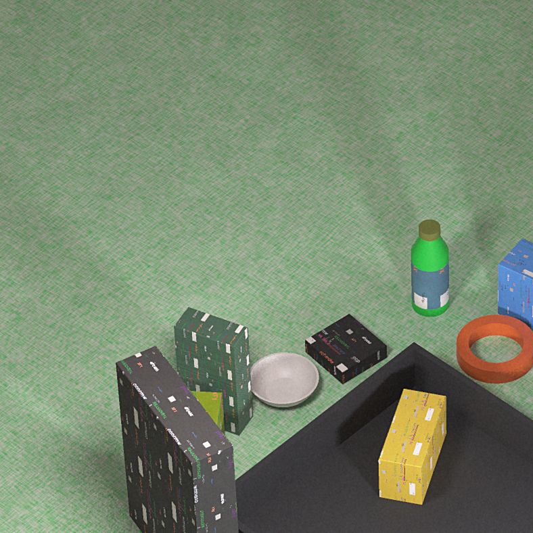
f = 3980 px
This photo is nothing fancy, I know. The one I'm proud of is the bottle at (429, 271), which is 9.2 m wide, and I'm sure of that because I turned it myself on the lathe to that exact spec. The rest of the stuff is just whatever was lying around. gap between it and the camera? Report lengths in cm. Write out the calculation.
9.2 m can't be right, so I'll go by the picture.
Real size ≈ 5.1 cm
Opposite edges: (411, 268), (448, 268)
Size in pixels = 448 - 411 = 37 px
Depth = focal length * real size / size in pixels = 3980 * 5.1 / 37 = 548.6 cm
